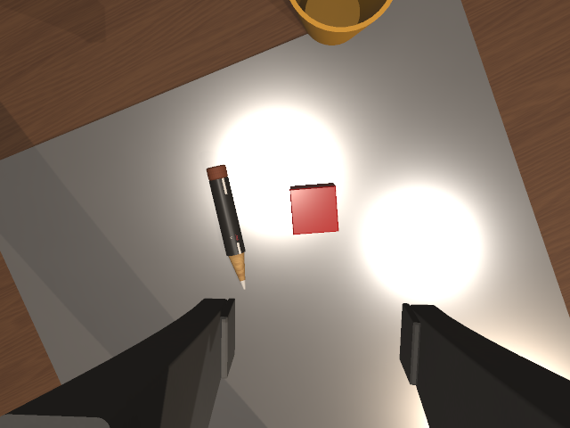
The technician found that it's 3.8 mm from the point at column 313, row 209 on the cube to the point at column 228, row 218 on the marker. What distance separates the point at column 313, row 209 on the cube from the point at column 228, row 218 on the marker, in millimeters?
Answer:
Roughly 72 mm. The 3.8 mm figure must have the wrong number or unit.
